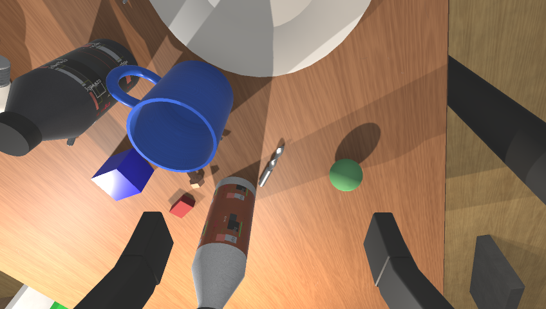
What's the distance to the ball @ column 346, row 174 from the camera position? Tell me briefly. Maybe 0.335 metres.
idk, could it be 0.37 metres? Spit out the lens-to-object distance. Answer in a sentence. That's 0.335 metres.
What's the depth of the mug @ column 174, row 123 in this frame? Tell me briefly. Somewhere near 0.317 metres.
